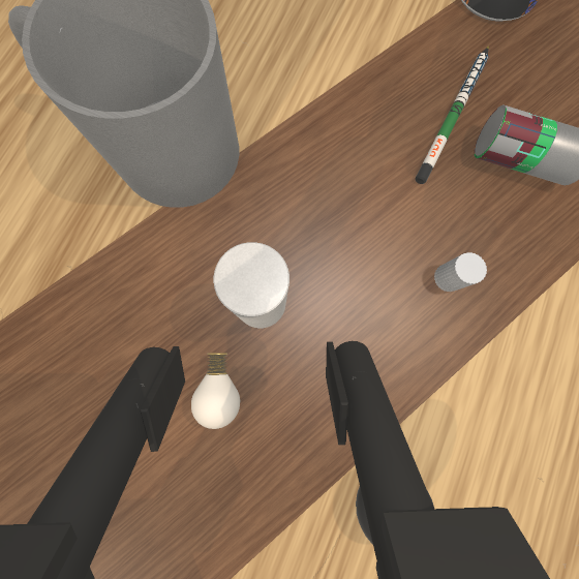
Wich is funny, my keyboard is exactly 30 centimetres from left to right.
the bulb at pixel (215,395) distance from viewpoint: 18 centimetres
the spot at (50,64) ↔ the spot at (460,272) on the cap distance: 23.2 centimetres
